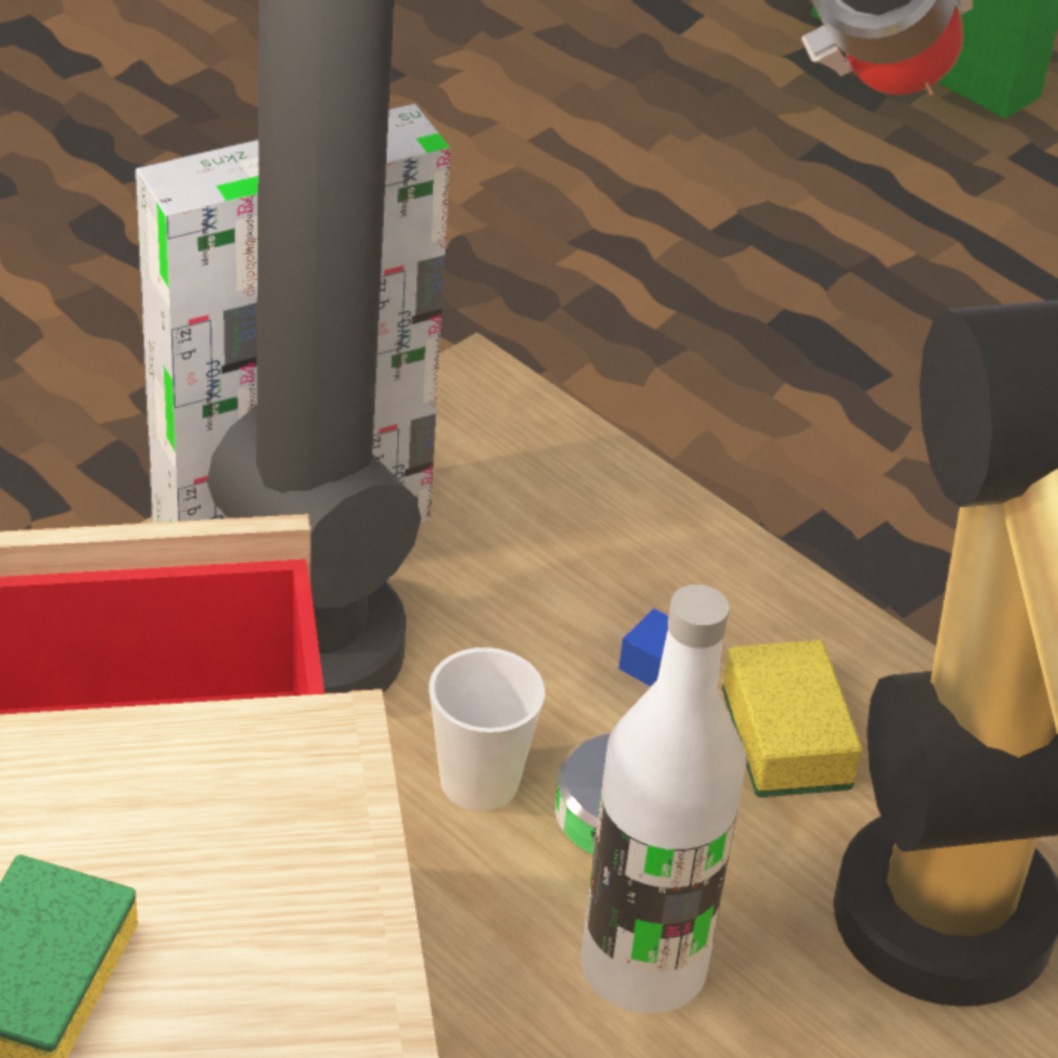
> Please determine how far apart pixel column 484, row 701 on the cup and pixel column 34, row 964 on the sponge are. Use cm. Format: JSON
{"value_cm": 55.3}
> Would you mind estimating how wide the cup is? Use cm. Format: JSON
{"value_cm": 6.3}
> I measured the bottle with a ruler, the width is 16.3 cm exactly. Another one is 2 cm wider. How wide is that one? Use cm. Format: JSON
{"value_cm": 18.3}
